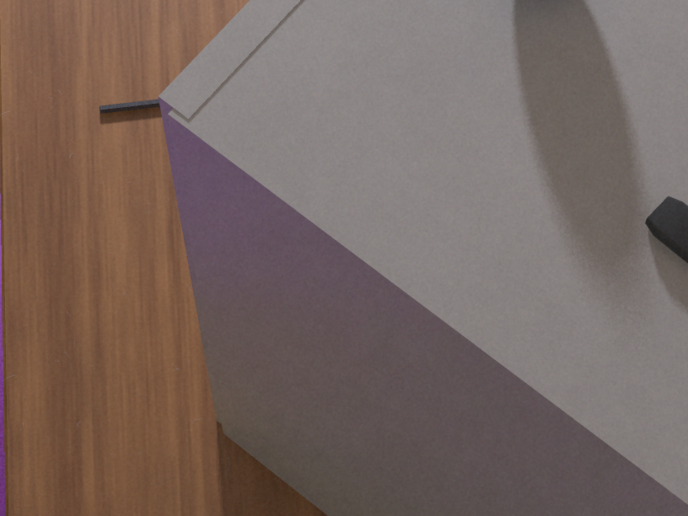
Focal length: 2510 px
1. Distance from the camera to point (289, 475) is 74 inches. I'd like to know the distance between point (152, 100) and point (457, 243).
Straight line: 27 inches.
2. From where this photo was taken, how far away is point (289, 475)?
74 inches from the camera.
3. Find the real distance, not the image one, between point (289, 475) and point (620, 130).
I get 21.8 inches.
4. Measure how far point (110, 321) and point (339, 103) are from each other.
It comes to 22.8 inches.
